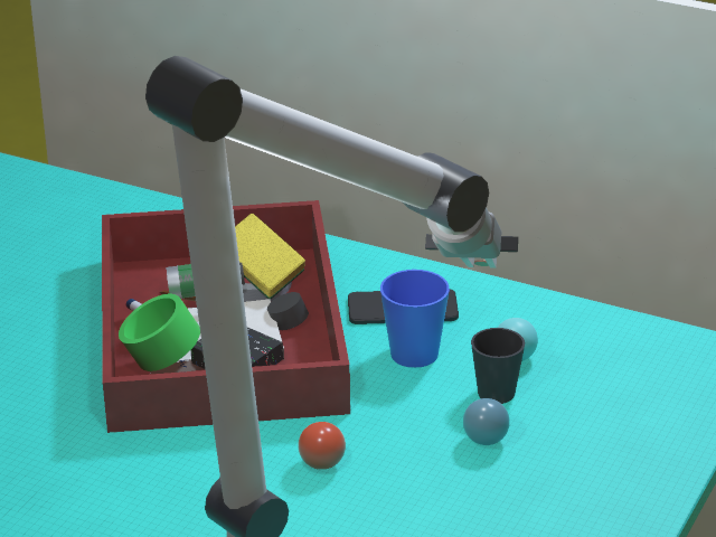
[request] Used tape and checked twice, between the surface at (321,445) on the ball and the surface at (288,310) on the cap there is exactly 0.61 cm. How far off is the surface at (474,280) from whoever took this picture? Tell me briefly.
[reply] 274 cm.
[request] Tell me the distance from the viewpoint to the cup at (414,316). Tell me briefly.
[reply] Approximately 251 cm.
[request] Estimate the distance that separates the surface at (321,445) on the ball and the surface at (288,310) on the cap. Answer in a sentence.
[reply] That 0.61 cm doesn't fit this picture. I'd estimate 30 cm.
